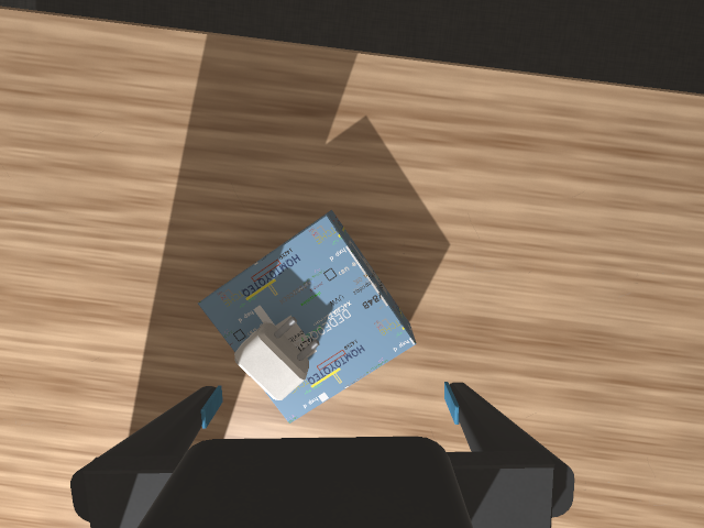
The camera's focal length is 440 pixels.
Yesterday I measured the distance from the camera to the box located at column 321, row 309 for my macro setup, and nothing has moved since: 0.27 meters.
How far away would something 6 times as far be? 1.62 meters
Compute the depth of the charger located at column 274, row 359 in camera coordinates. roughly 0.249 meters
